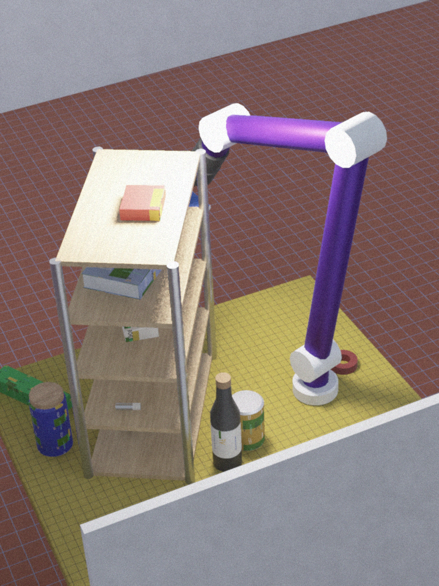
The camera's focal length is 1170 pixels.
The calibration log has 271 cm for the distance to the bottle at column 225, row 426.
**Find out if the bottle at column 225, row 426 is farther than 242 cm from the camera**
Yep.

